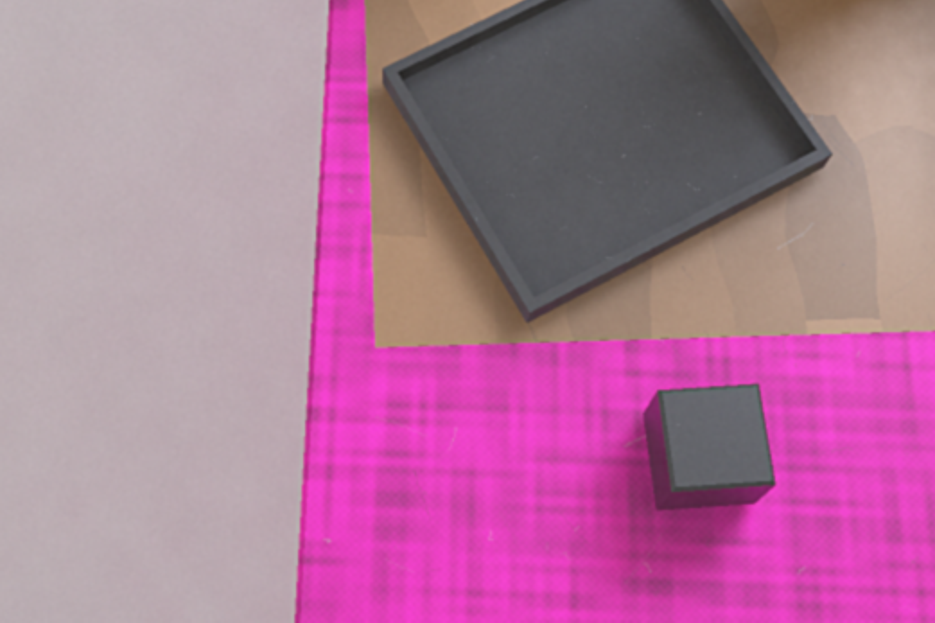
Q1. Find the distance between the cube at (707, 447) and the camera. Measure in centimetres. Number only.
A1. 44.1

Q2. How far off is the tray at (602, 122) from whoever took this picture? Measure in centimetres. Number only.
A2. 51

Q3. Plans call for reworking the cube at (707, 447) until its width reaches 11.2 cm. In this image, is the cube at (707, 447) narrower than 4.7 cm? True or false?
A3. True.

